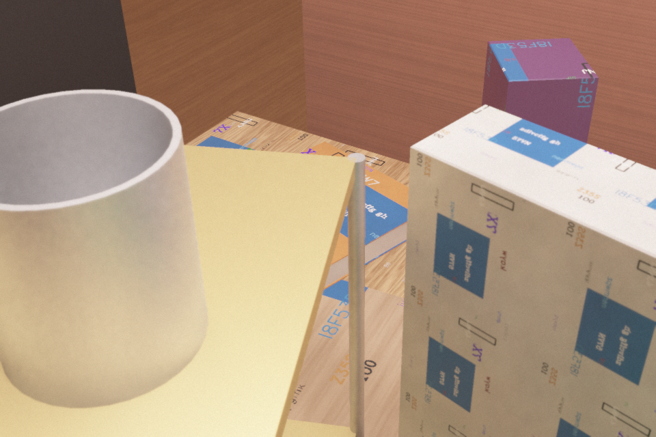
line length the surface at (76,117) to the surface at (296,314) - 12 centimetres
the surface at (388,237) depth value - 75 centimetres
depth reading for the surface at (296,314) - 34 centimetres
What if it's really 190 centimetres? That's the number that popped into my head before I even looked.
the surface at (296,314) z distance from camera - 34 centimetres
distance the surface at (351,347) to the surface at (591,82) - 27 centimetres
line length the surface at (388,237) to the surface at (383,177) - 9 centimetres
